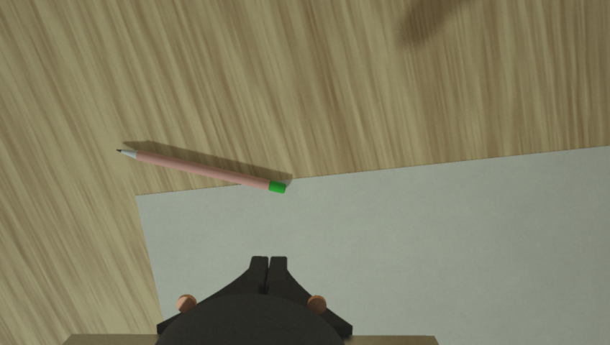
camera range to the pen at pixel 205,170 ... 23.2 centimetres.
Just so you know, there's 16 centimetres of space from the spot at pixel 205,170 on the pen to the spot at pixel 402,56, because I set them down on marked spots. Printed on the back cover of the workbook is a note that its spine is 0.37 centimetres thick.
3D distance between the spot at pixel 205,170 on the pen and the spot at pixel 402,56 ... 16 centimetres.
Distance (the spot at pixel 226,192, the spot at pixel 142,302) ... 11.7 centimetres.
